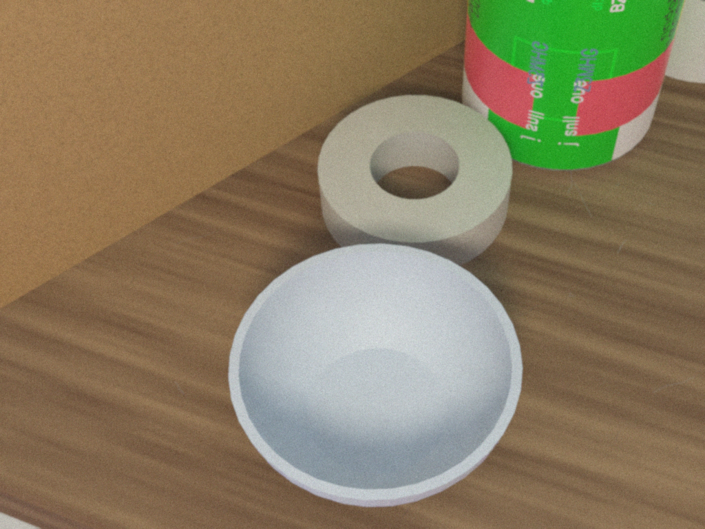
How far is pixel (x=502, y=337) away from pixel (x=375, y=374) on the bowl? 4.7 centimeters
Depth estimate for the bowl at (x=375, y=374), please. 33.6 centimeters
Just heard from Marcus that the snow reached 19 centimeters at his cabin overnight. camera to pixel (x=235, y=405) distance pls 29.8 centimeters
